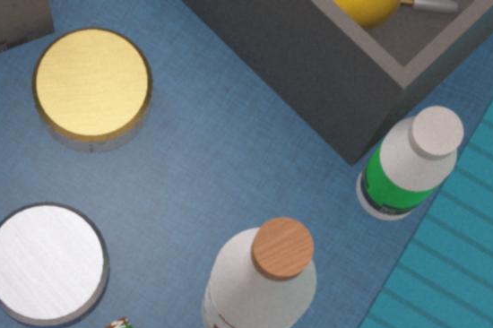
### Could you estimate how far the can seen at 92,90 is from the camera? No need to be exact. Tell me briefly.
The depth of the can seen at 92,90 is 79 cm.

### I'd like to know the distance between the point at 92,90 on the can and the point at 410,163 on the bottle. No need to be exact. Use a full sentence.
The Euclidean distance from the point at 92,90 on the can to the point at 410,163 on the bottle measures 23 cm.

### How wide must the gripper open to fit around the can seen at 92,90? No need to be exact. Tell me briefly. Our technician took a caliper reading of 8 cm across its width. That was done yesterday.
The can seen at 92,90 measures 8 cm across.

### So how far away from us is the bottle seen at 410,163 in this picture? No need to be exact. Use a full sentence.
Relative to the camera, the bottle seen at 410,163 sits at a depth of 67 cm.

